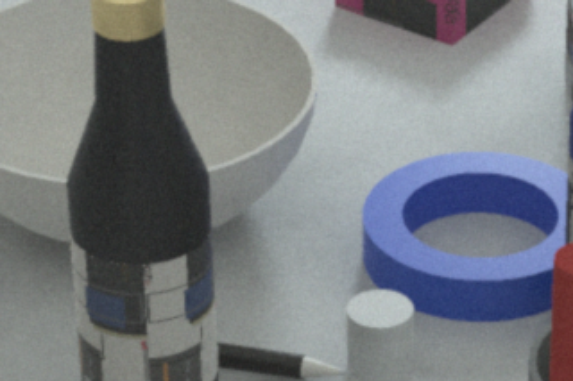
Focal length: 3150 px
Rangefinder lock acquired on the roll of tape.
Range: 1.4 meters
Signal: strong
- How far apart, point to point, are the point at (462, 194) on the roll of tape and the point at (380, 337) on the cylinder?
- It comes to 0.13 meters.
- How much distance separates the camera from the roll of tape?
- I'll go with the given 1.4 meters.
